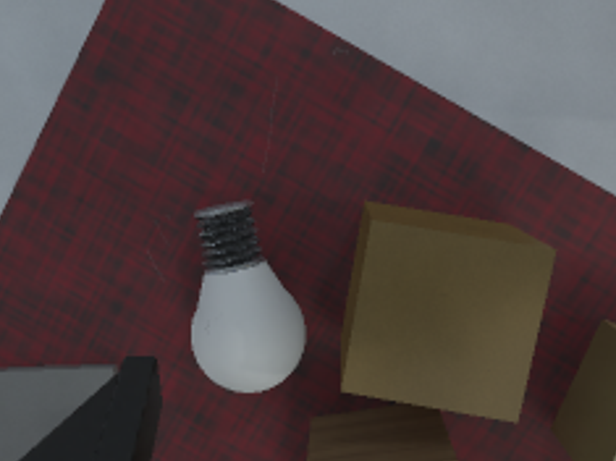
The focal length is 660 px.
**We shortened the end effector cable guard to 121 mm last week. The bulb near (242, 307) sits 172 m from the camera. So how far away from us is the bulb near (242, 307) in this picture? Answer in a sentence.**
About 172 mm, going by the photo. Is 172 m a typo?

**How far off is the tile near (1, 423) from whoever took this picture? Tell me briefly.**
Roughly 207 mm.

